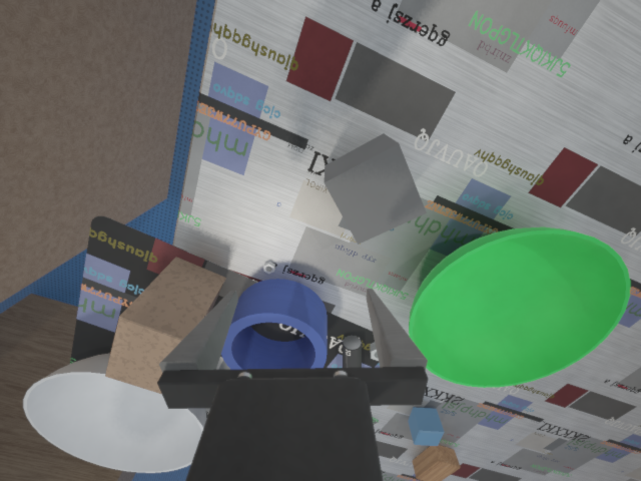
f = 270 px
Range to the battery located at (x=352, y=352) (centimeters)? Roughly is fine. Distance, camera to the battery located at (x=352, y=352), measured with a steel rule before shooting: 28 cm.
28 cm.
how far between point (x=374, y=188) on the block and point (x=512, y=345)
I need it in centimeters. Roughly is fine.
23 cm.
